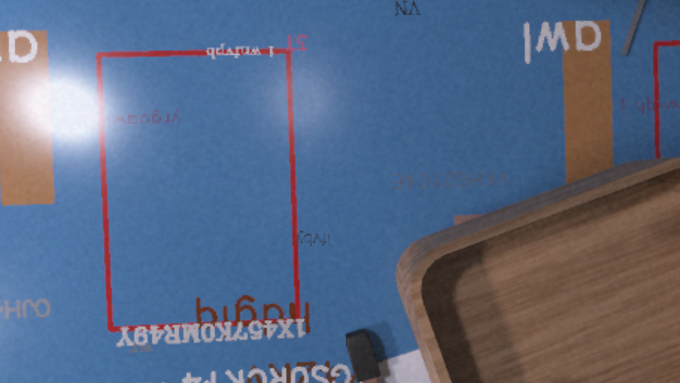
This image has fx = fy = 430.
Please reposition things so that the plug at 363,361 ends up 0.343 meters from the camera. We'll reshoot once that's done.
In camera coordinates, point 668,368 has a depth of 0.268 meters.
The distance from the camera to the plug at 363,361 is 0.245 meters.
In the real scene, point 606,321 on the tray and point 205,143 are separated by 0.264 meters, point to point.
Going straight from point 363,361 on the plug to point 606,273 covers 0.157 meters.
